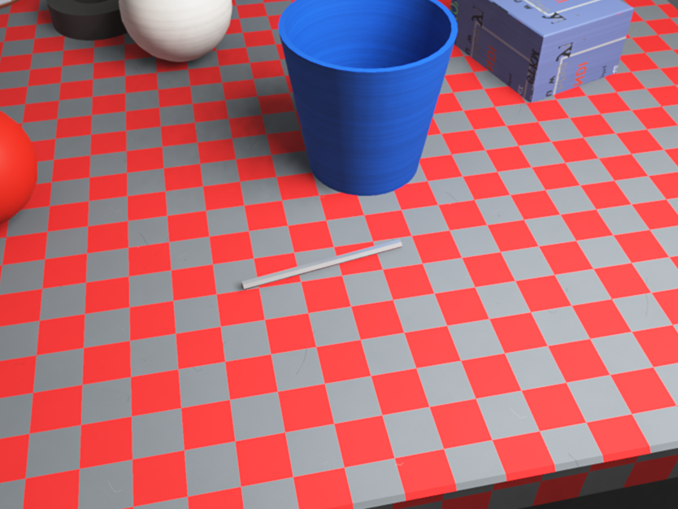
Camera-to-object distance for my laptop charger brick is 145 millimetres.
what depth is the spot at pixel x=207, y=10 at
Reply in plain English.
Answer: The spot at pixel x=207, y=10 is at a depth of 484 millimetres.
